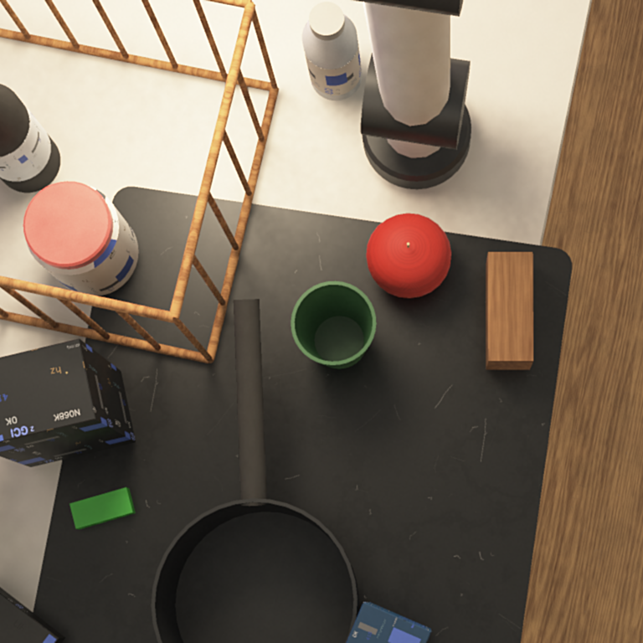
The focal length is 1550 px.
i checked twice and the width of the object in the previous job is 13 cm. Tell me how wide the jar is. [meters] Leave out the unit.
0.08
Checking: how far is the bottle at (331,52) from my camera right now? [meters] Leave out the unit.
1.34
